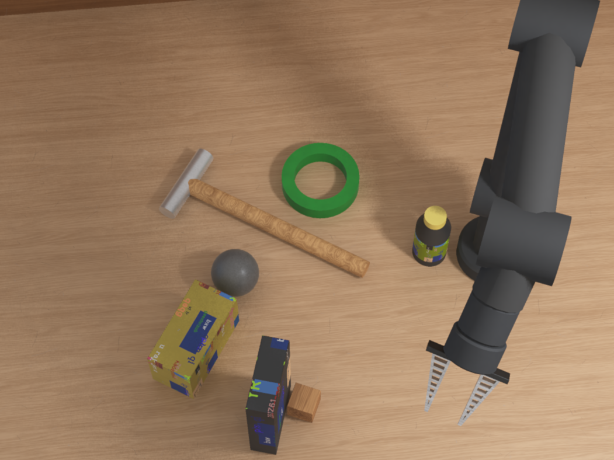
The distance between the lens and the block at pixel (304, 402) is 1.8 meters.
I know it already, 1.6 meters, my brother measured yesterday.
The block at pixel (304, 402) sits 1.6 meters from the camera.
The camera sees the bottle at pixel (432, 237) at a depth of 1.65 meters.
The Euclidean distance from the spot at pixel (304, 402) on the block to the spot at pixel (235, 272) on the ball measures 0.18 meters.
